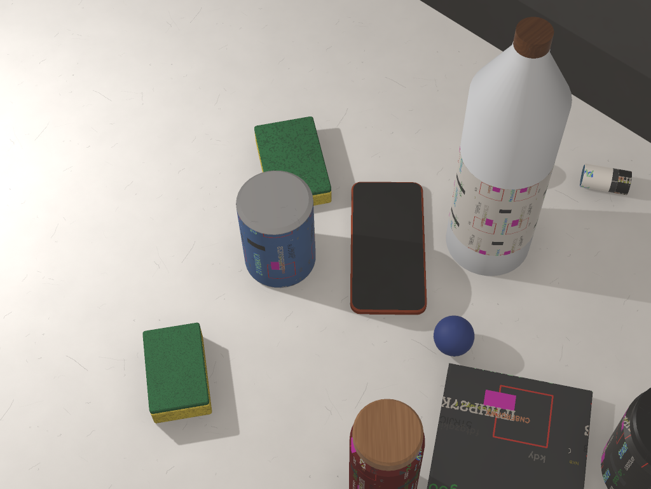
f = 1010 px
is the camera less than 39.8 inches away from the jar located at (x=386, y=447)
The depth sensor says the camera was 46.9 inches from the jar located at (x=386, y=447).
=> Nope
